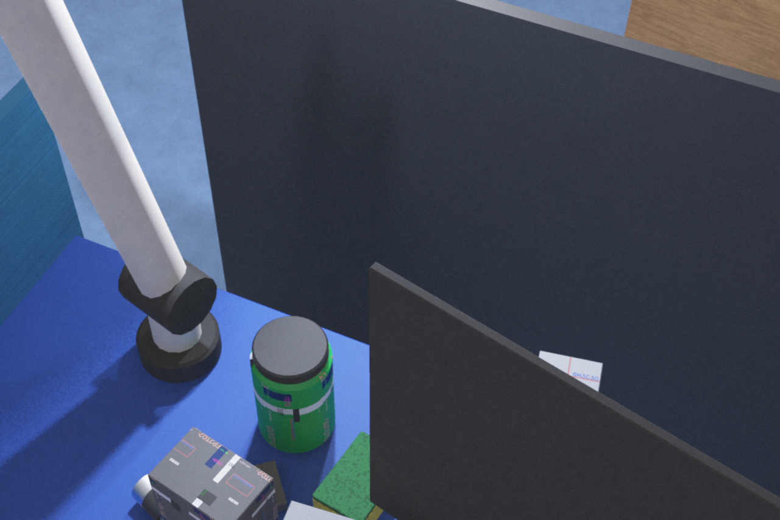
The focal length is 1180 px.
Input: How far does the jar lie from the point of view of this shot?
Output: The camera is 116.9 centimetres from the jar.
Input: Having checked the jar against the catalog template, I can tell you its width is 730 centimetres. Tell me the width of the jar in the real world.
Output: 730 centimetres can't be right. It looks like about 8.1 centimetres.
